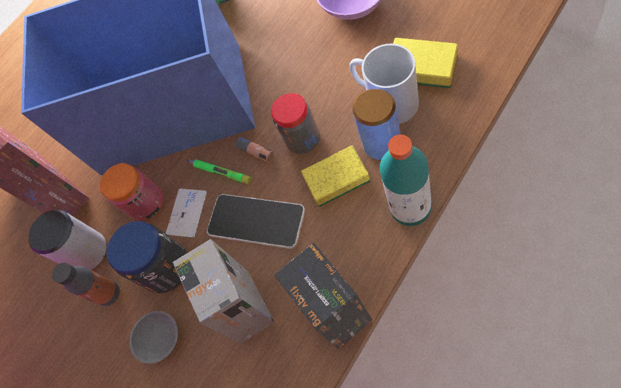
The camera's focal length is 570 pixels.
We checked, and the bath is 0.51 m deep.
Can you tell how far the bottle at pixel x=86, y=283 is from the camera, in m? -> about 0.877 m
